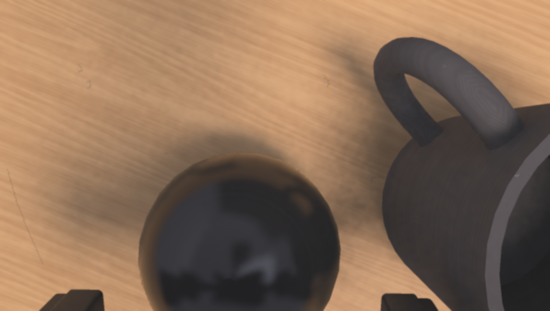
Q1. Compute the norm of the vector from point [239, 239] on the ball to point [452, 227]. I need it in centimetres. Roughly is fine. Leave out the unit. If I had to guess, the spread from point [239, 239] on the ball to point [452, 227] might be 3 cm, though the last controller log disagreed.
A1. 5

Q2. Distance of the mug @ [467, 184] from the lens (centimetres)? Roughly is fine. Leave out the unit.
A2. 10

